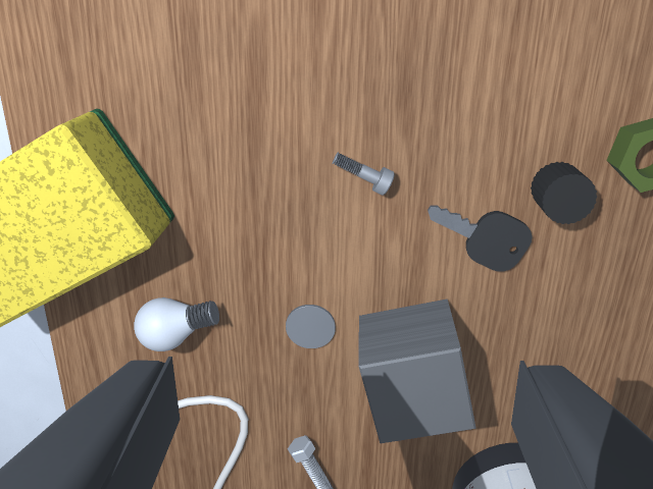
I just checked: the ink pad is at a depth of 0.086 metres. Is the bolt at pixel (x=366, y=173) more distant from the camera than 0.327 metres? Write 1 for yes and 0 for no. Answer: 0
